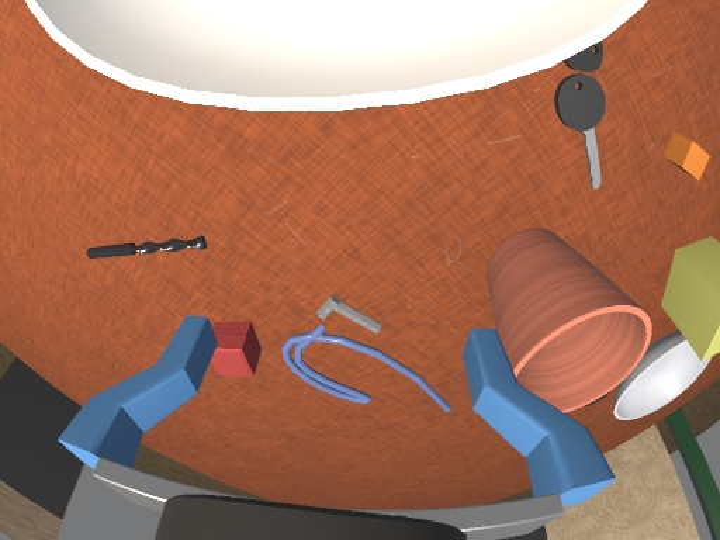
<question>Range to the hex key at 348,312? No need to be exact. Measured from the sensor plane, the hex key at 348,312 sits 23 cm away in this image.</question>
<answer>23 cm.</answer>
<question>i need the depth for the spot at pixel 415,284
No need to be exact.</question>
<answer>22 cm.</answer>
